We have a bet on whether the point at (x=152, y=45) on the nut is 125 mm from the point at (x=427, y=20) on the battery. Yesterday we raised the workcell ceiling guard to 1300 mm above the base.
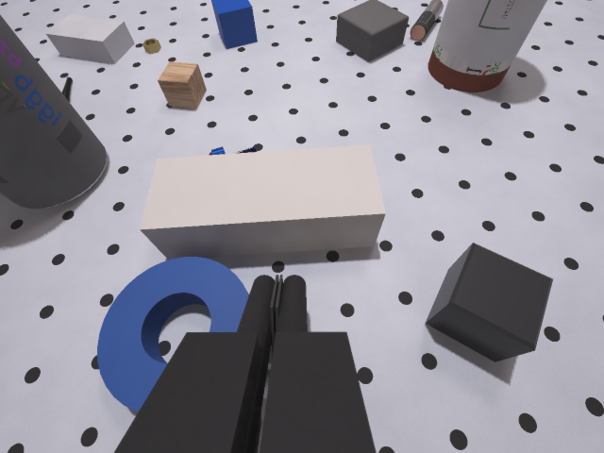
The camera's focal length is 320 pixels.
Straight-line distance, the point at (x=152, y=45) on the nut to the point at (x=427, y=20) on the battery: 249 mm.
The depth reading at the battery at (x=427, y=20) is 281 mm.
